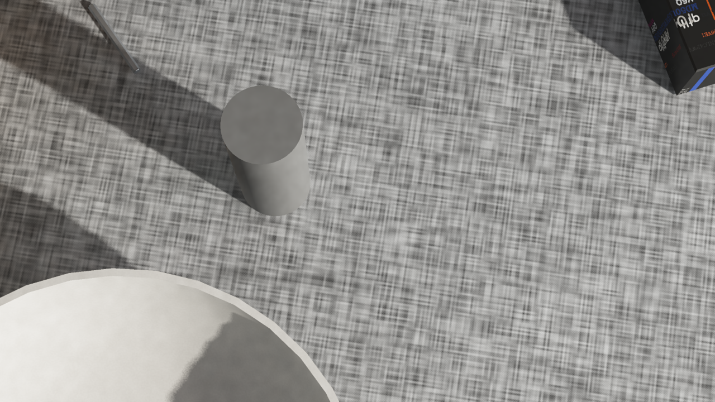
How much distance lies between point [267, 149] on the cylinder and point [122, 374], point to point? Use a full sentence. Measured in 3D, the distance from point [267, 149] on the cylinder to point [122, 374] is 125 millimetres.
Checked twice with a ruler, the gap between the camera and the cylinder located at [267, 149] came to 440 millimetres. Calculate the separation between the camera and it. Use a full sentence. The depth of the cylinder located at [267, 149] is 440 millimetres.
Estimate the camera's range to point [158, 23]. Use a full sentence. Point [158, 23] sits 542 millimetres from the camera.
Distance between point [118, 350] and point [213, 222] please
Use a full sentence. The vector from point [118, 350] to point [213, 222] has a length of 69 millimetres.
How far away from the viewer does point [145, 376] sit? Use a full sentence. The distance from the camera to point [145, 376] is 497 millimetres.
